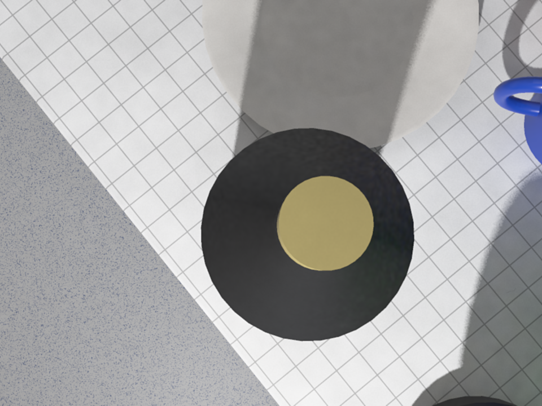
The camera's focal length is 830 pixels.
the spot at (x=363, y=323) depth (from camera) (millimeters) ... 336
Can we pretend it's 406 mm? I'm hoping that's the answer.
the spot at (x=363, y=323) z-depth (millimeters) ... 336
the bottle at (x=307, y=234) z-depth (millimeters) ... 262
